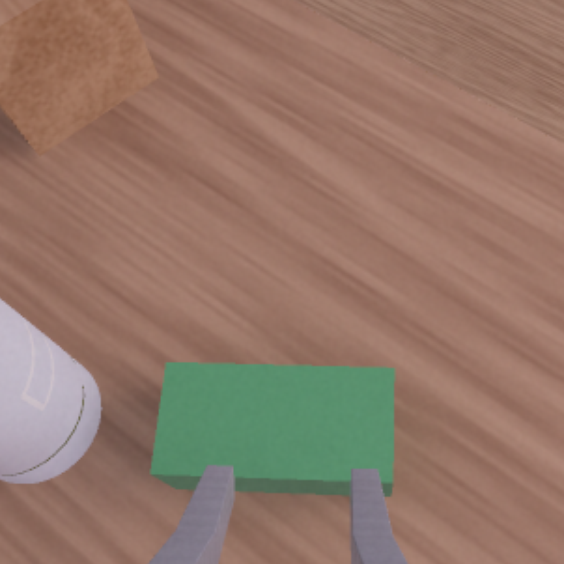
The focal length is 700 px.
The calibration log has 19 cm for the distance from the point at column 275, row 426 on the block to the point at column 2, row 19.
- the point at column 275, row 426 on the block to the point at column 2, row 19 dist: 19 cm
